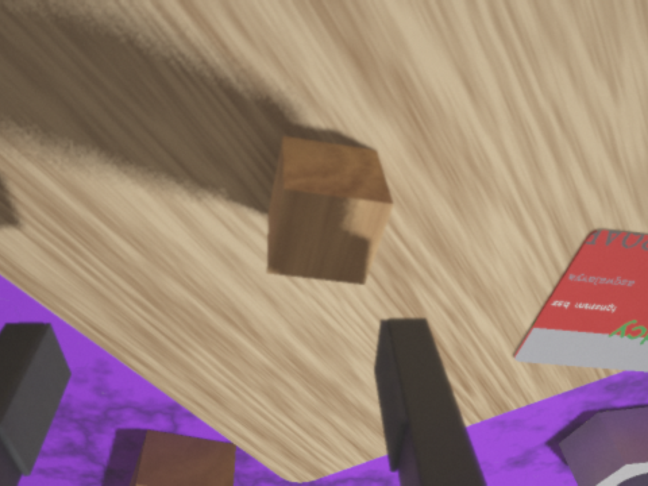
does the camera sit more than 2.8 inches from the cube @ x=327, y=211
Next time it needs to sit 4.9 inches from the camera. Yes
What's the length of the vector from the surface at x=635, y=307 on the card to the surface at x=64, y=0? About 6.7 inches
